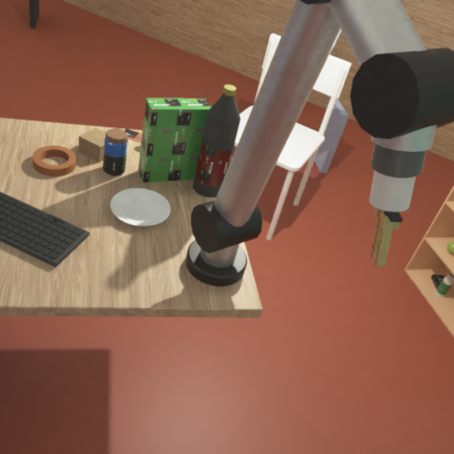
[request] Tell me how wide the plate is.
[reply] ~15 cm
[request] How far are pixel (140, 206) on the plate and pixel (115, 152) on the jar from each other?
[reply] ~17 cm
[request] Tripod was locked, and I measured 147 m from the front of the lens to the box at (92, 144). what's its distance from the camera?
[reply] That 147 m doesn't fit this picture. I'd estimate 147 cm.
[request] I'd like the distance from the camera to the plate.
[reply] ~137 cm
